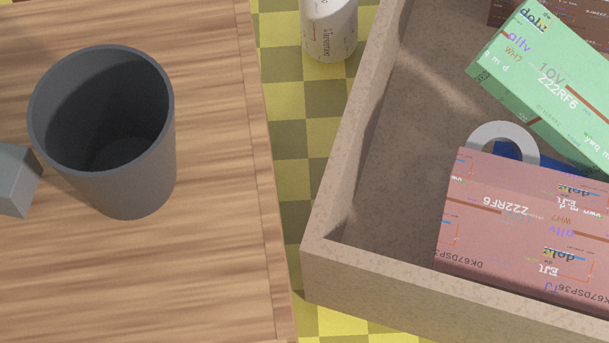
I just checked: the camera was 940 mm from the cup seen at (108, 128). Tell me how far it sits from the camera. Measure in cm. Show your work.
Depth = 94.0 cm (given)
Answer: 94.0 cm
